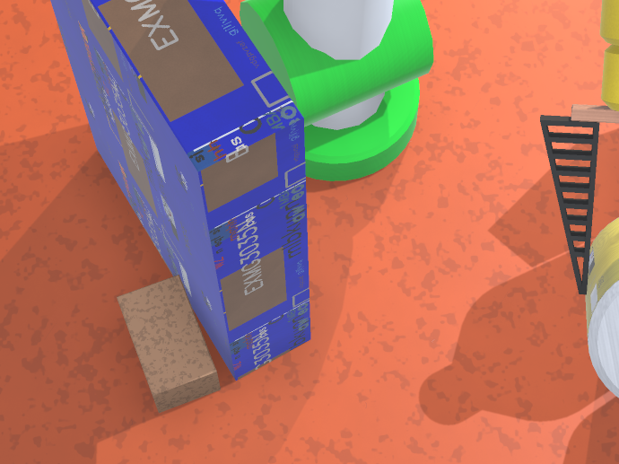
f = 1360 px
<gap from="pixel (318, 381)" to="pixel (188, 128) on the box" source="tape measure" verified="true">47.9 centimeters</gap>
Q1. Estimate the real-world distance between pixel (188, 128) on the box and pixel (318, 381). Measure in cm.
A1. 47.9 centimeters

